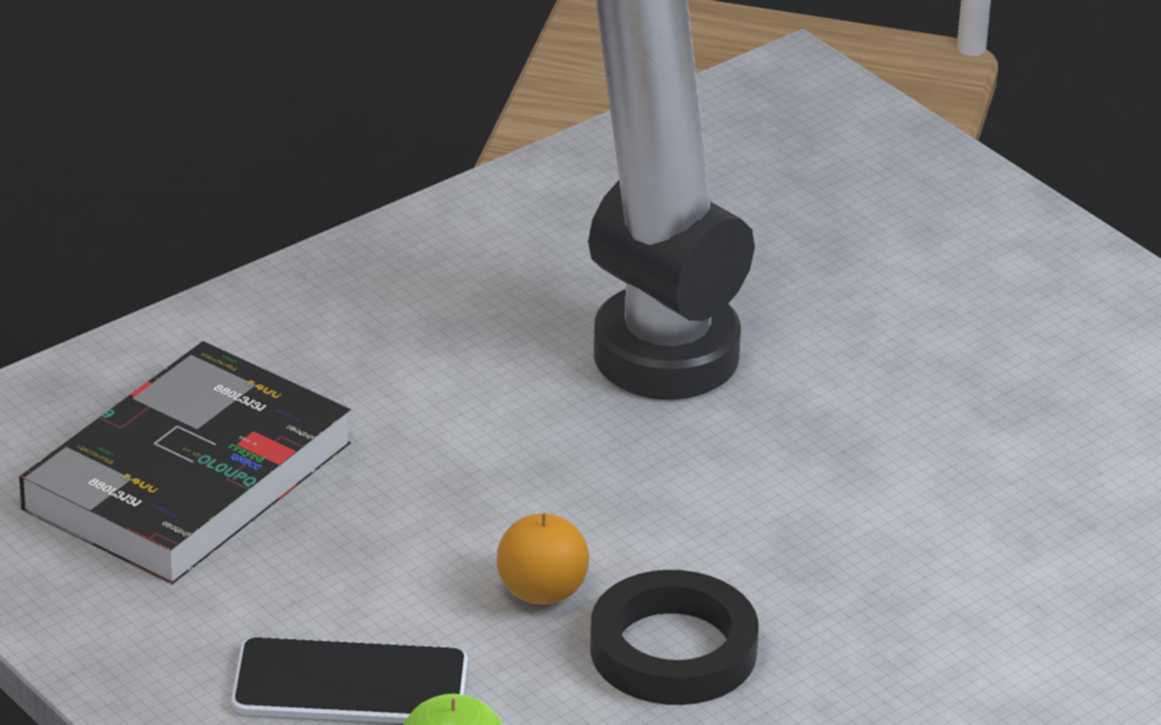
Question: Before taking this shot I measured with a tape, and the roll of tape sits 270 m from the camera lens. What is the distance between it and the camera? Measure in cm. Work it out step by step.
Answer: 270 m can't be right, so I'll go by the picture.
Actual size ≈ 11.2 cm
Edge pixels: (590, 634), (758, 639)
Apparent size = sqrt((758 - 590)^2 + (639 - 634)^2) = 168 px
Focal length ≈ 4240 px
Depth = focal length * actual size / apparent size = 4240 * 11.2 / 168 = 282.7 cm
